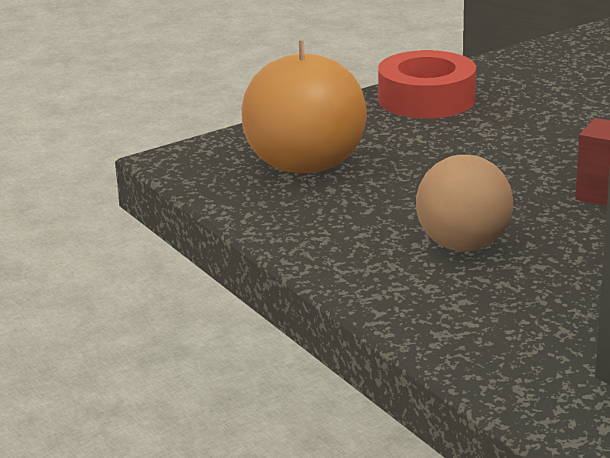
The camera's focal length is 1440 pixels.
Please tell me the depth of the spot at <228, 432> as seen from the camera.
1989 millimeters
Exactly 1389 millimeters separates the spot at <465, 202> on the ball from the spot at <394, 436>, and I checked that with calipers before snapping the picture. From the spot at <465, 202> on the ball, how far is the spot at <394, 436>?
1389 millimeters
